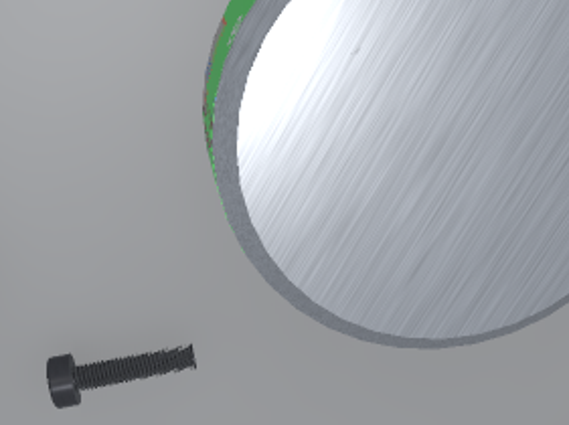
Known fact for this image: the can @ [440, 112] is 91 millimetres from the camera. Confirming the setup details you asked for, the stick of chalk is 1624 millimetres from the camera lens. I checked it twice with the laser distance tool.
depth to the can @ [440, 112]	91 millimetres
